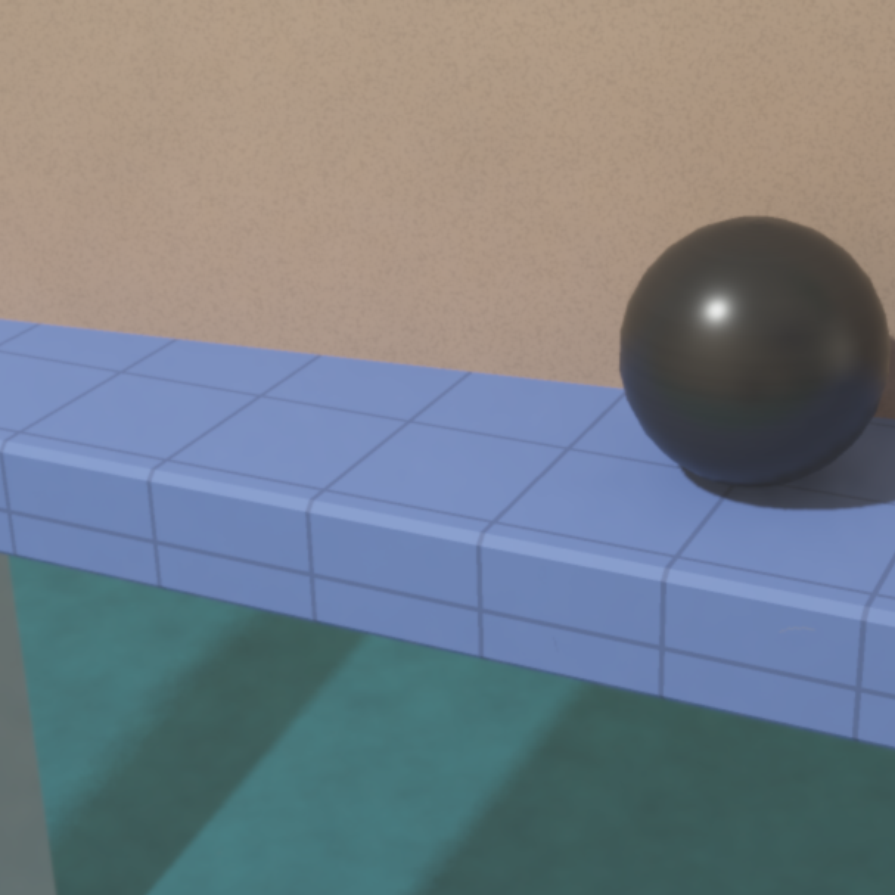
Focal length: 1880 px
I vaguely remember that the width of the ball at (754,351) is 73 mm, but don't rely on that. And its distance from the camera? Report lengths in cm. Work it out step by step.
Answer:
Actual span ~ 5.5 cm
Opposite edges: (620, 350), (889, 350)
Span in the image = 889 - 620 = 269 px
Depth = focal length * actual span / span in the image = 1880 * 5.5 / 269 = 38.4 cm
